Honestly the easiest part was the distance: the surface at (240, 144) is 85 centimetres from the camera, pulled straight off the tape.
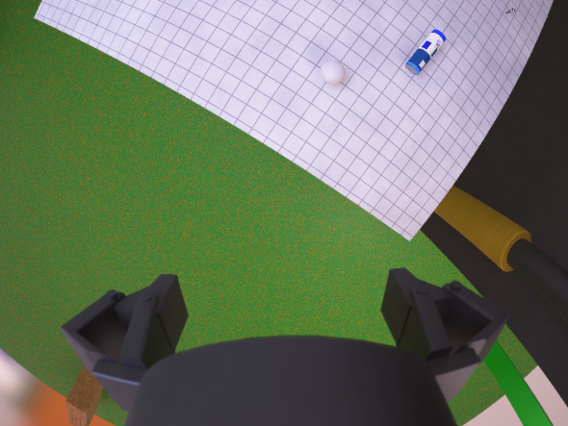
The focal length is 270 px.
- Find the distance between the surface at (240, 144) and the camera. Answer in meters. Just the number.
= 0.85
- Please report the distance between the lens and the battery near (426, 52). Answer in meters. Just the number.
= 0.192
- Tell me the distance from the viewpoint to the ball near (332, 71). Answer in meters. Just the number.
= 0.197
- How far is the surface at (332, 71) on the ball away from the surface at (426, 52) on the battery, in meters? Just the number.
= 0.093
